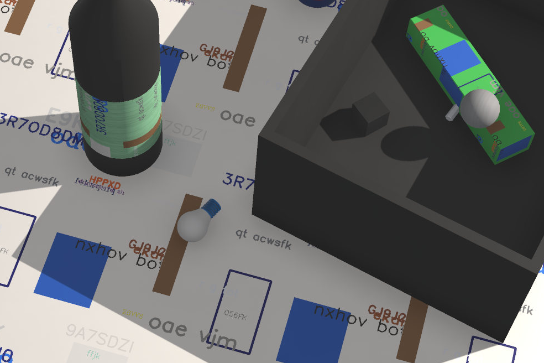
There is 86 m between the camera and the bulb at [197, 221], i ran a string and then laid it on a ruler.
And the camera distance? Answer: Roughly 1.52 m. The 86 m figure must have the wrong number or unit.
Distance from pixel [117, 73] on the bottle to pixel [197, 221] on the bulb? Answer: Around 0.21 m.
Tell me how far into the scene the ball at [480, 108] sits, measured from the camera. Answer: 1.55 m, roughly.
